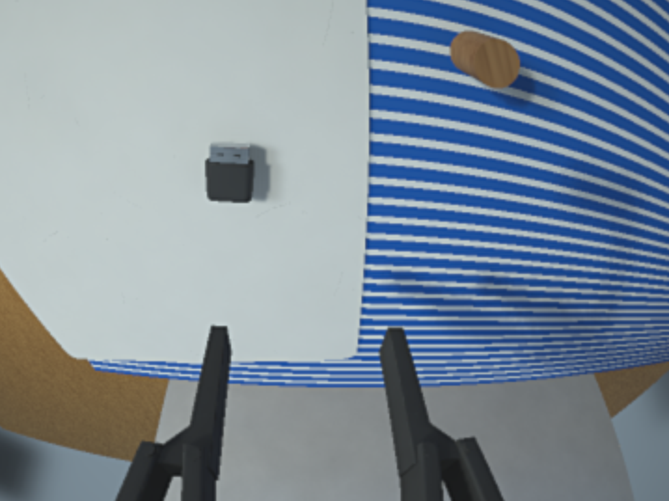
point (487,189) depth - 21 cm.
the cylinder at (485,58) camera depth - 13 cm.
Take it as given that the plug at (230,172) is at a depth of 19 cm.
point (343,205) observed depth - 22 cm.
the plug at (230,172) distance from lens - 19 cm.
